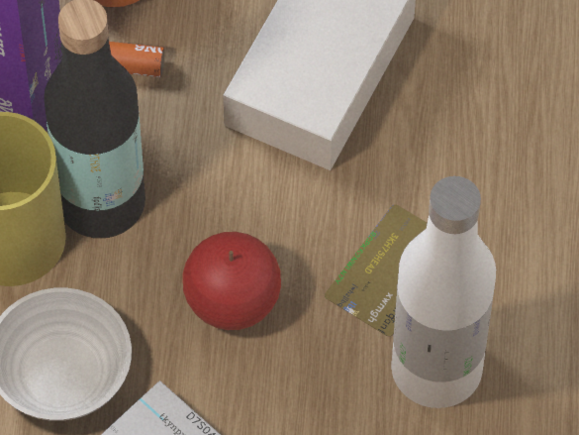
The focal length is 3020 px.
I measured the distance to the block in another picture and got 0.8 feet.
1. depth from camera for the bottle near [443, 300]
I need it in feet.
6.1 feet.
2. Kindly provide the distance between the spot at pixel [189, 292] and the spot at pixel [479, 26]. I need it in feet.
1 foot.
